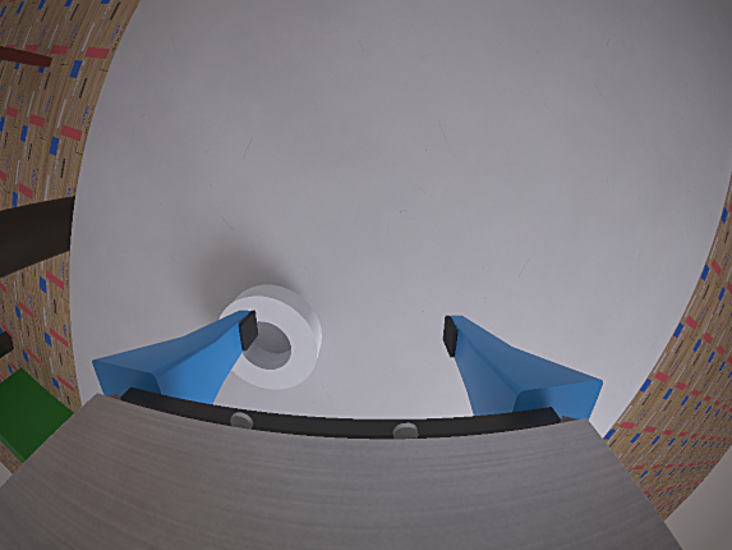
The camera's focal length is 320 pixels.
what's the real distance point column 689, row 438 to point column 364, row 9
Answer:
~2785 mm
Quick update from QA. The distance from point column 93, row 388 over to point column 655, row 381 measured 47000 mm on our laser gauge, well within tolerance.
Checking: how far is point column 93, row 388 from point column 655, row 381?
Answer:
47000 mm can't be right. It looks like about 1807 mm.
